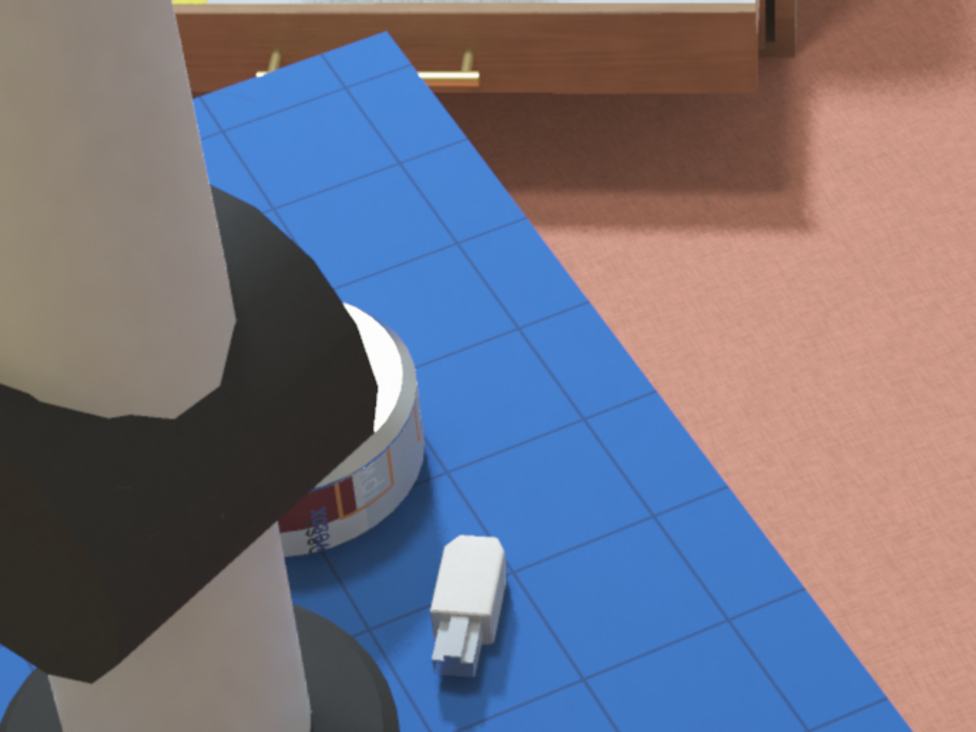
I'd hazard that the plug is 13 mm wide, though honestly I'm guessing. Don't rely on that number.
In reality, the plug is 19 mm wide.
